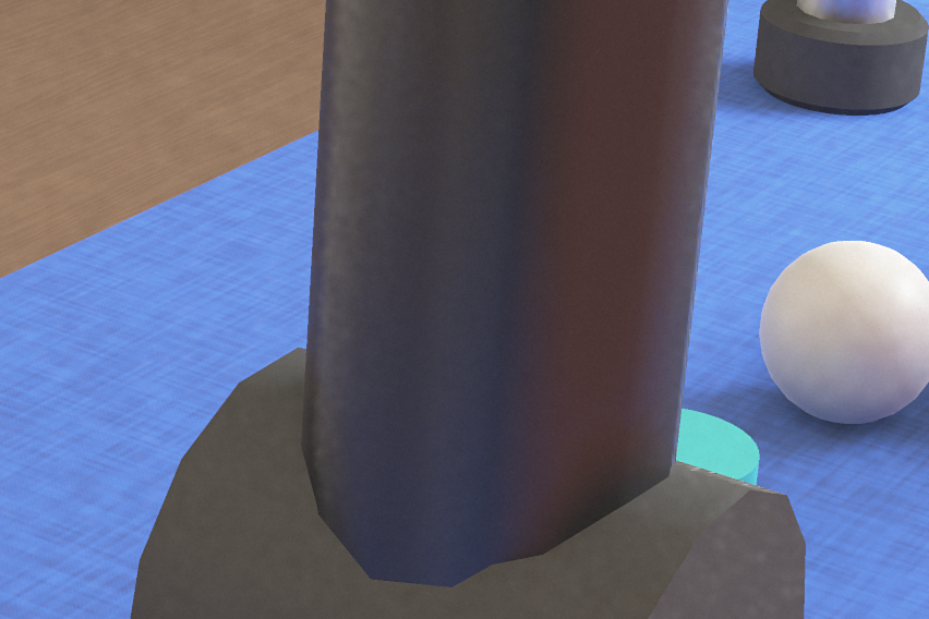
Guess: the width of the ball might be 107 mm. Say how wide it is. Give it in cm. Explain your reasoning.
Distance from the camera ≈ 89.5 cm
Edge pixels: (779, 278), (924, 386)
Span in pixels = √((924 − 779)² + (386 − 278)²) = 181 px
Focal length ≈ 2930 px
Actual span = distance from the camera × span in pixels ÷ focal length = 89.5 × 181 ÷ 2930 = 5.5 cm
